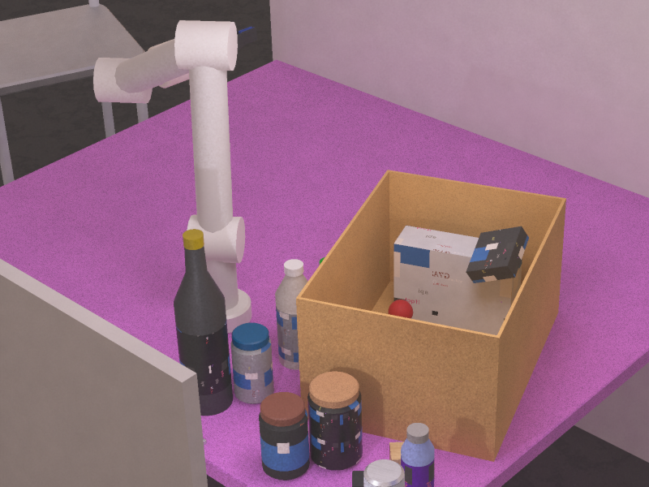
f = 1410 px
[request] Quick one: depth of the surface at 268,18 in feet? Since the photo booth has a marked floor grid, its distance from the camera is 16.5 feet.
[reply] 16.5 feet
